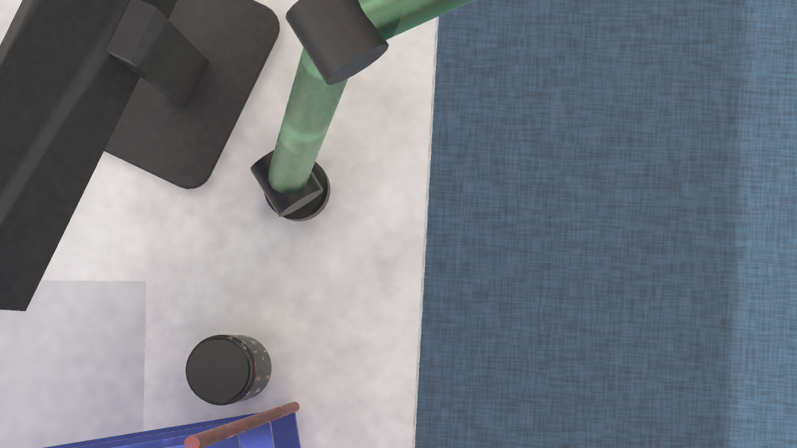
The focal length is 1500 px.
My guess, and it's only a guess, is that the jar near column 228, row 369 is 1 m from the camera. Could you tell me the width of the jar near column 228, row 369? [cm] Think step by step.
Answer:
Depth ≈ 148.1 cm
Endpoints: (228, 335), (228, 404)
Size in the image = 404 − 335 = 69 px
True size = depth × size in the image ÷ focal length = 148.1 × 69 ÷ 1500 = 6.8 cm
